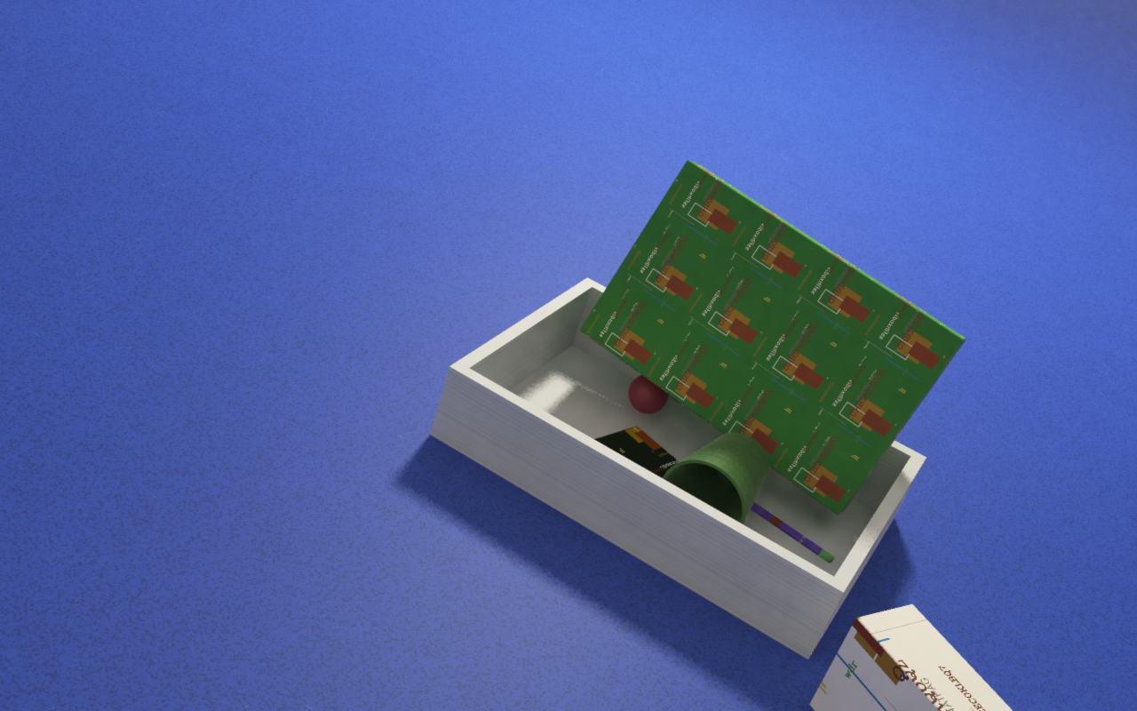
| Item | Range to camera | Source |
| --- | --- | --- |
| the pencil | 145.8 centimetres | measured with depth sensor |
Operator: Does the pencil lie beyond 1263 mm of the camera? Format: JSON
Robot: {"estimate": true}
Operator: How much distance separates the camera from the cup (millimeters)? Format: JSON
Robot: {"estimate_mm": 1382}
